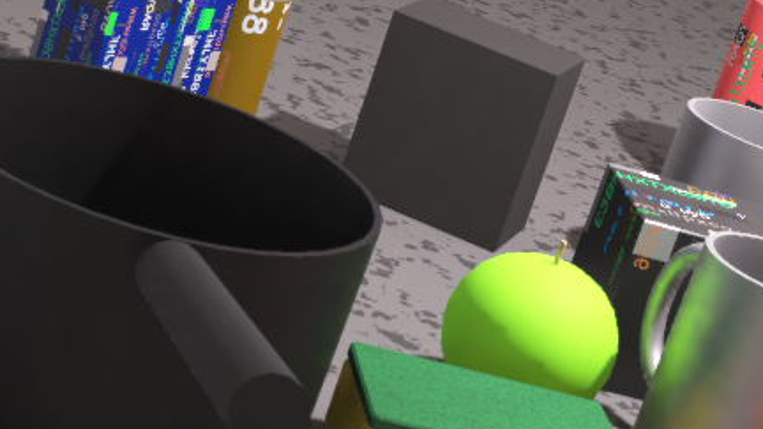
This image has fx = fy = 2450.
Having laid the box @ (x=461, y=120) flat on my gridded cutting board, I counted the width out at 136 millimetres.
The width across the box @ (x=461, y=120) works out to 136 millimetres.
